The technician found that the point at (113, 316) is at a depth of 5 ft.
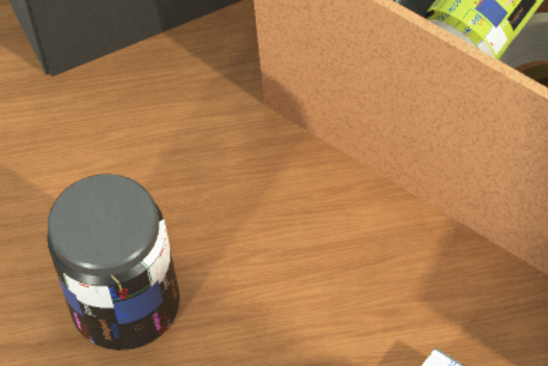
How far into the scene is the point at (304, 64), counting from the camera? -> 5 ft
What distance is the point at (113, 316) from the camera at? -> 5 ft
